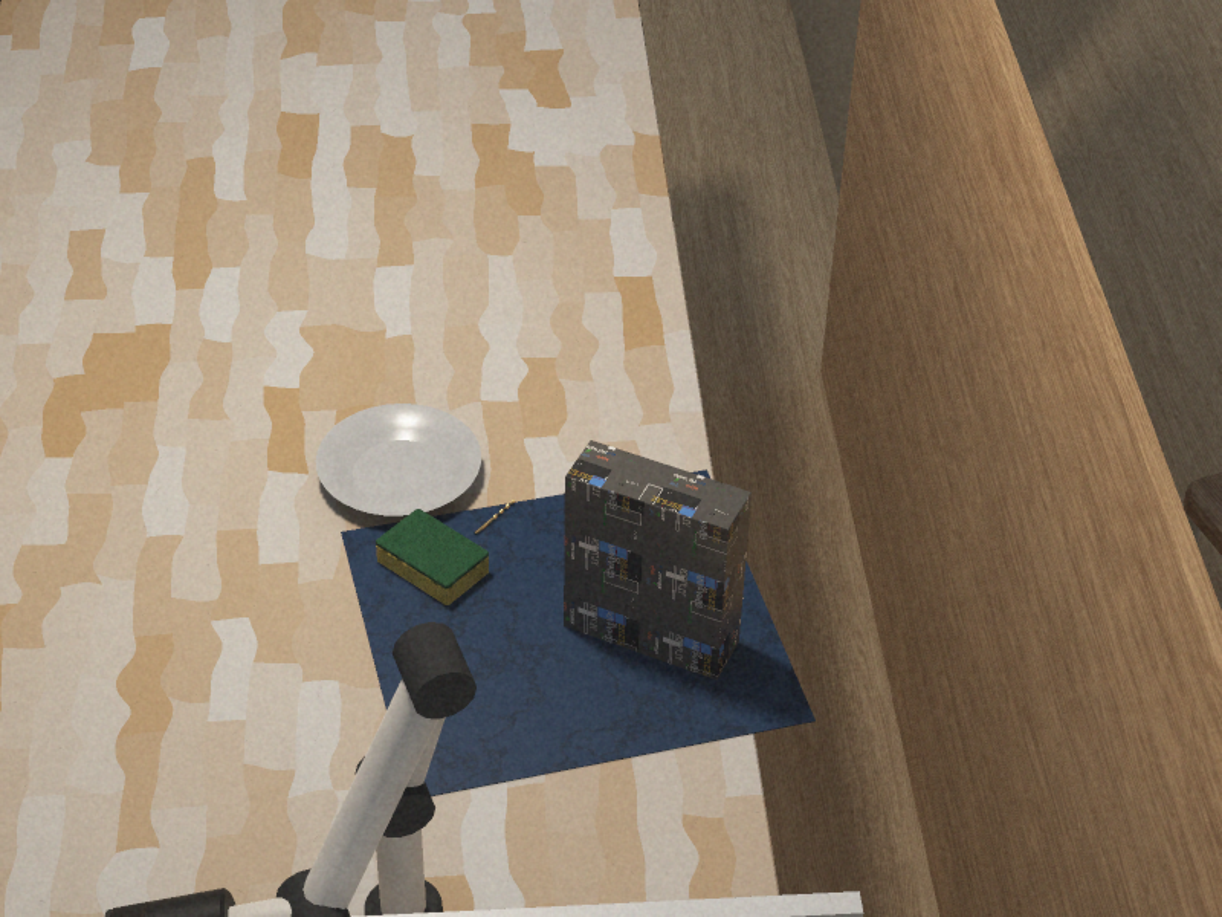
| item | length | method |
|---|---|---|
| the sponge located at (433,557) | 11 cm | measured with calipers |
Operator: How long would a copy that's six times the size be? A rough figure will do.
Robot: 66 cm.
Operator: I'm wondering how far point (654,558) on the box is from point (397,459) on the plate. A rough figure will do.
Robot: About 43 cm.
